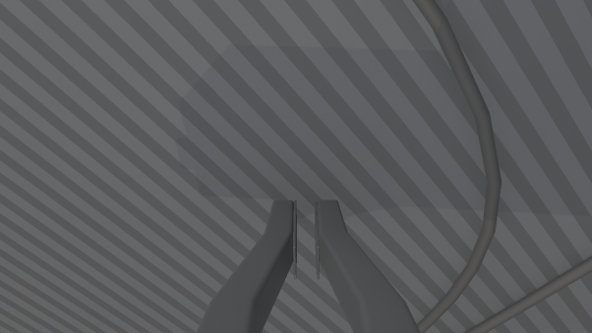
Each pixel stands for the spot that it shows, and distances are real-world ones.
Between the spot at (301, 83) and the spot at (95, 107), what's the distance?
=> The Euclidean distance from the spot at (301, 83) to the spot at (95, 107) measures 6.9 centimeters.
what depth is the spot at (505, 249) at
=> The distance between the lens and the spot at (505, 249) is 18.2 centimeters.
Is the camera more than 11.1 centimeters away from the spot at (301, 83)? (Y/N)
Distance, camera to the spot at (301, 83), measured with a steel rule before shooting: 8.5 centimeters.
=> N
